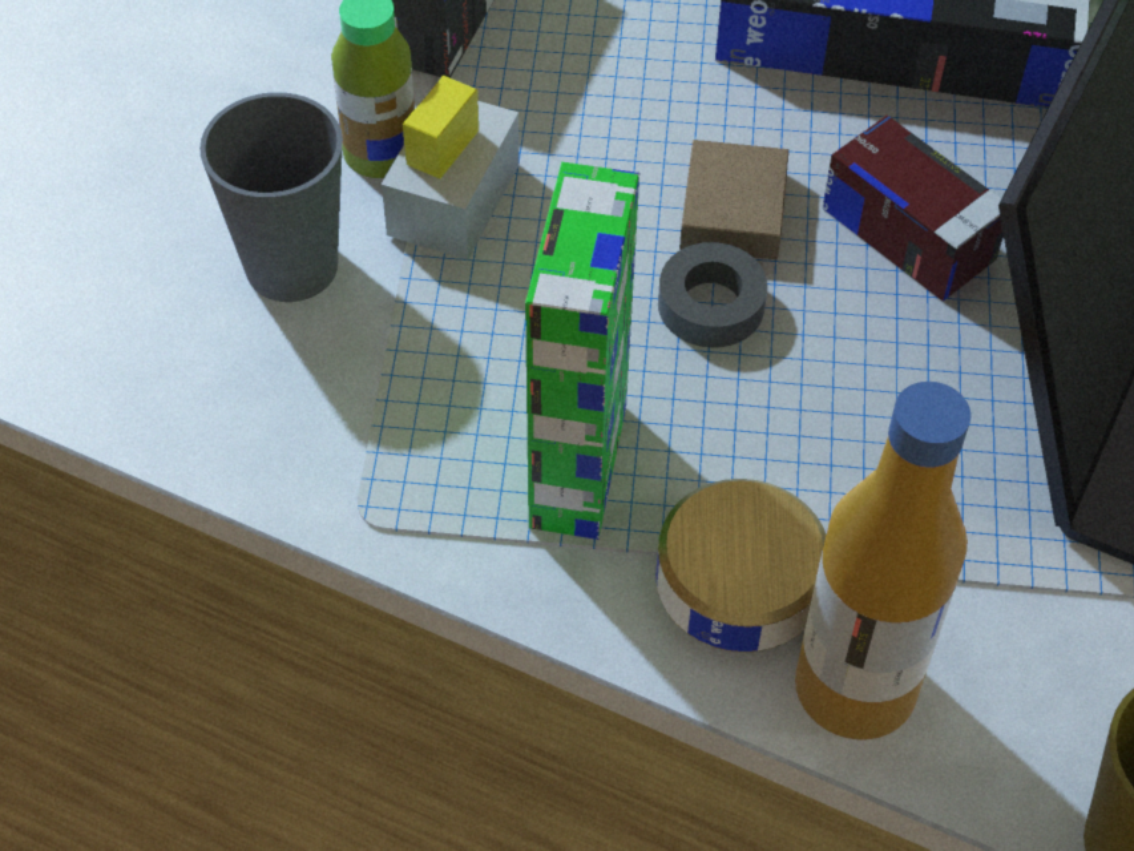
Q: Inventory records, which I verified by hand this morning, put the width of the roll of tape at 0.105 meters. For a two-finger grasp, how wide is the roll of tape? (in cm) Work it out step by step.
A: Real span = 10.5 cm, as given
Answer: 10.5 cm
